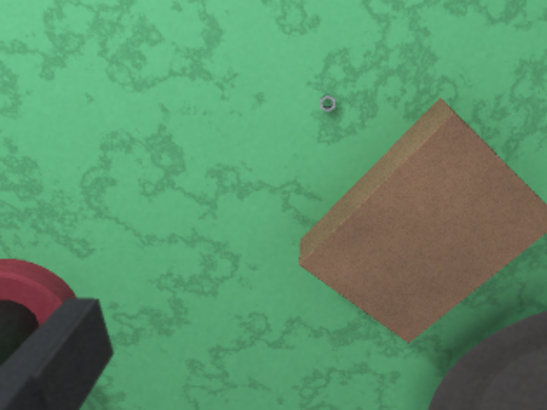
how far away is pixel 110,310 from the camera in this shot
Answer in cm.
42
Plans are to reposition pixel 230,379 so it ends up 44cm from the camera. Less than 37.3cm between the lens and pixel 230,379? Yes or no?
No
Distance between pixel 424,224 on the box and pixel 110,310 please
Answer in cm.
26.6
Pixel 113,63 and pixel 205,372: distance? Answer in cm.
26.9
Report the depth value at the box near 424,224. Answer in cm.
32.2
